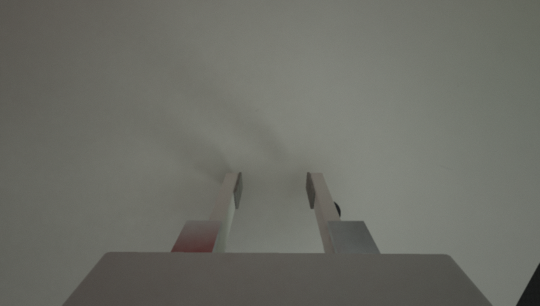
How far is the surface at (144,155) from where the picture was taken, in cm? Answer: around 17.1 centimeters
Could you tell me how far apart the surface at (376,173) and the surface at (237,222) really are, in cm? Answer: around 14.9 centimeters
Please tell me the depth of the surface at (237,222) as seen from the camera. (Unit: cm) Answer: around 17.6 centimeters
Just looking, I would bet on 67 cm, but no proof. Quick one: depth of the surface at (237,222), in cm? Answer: around 17.6 centimeters
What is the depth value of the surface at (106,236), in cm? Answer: around 15.7 centimeters
